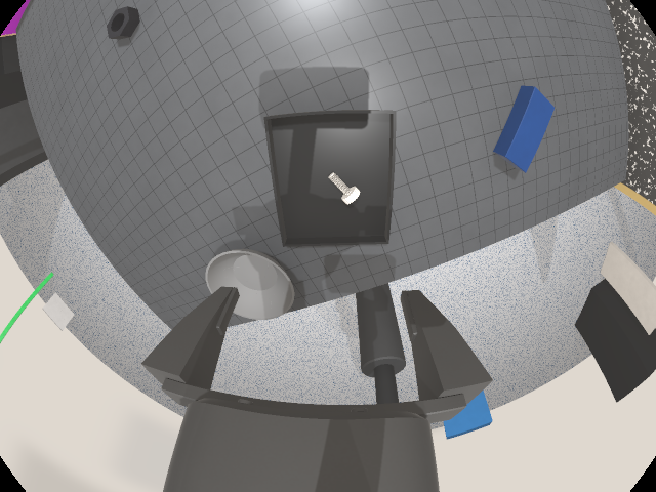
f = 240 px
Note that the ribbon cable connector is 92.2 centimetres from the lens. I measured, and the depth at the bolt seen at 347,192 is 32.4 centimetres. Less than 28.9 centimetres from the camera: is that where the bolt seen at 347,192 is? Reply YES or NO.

NO.

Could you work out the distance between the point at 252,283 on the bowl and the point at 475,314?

193.8 centimetres.

